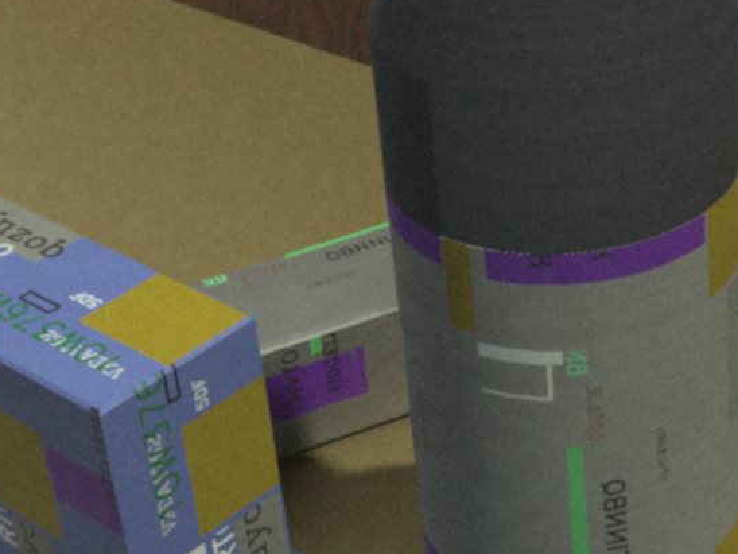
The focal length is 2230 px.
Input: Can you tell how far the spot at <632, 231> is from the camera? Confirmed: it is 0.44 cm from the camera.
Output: That 0.44 cm doesn't fit this picture. I'd estimate 0.438 m.
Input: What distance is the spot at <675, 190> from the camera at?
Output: About 0.438 m.
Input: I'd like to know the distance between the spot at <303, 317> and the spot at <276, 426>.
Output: About 0.032 m.
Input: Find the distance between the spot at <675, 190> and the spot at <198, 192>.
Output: About 0.36 m.
